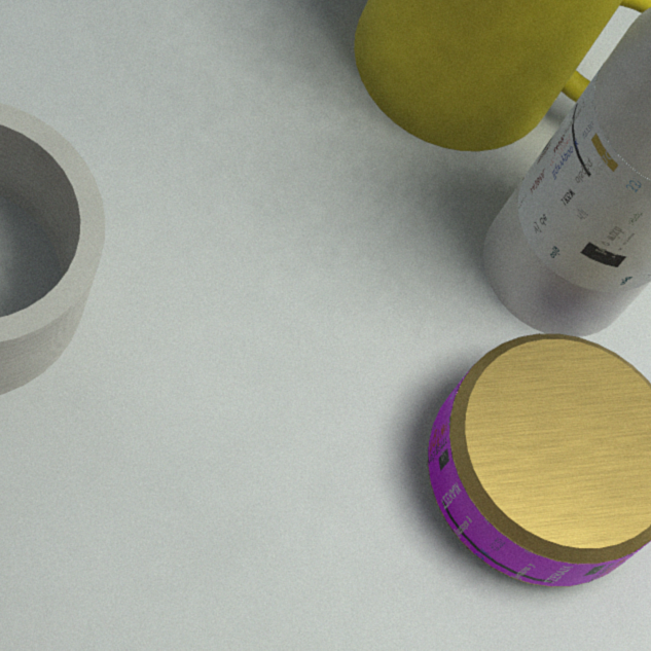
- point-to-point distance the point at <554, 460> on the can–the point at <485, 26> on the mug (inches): 6.1
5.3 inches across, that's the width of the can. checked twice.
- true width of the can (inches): 5.3
